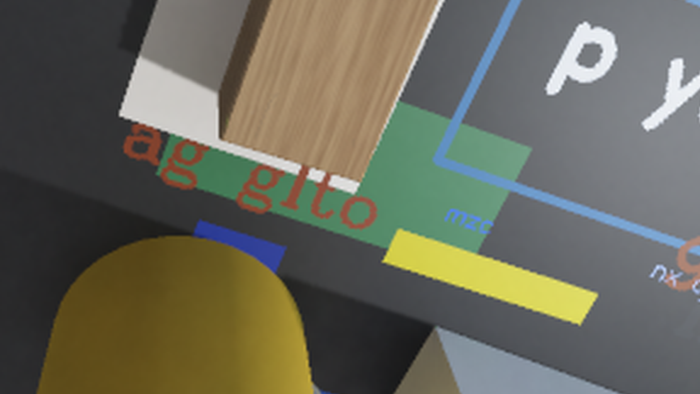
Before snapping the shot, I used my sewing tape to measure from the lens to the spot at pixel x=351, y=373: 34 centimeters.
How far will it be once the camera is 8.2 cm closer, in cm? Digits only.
25.8

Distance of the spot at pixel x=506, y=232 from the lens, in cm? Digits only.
32.4

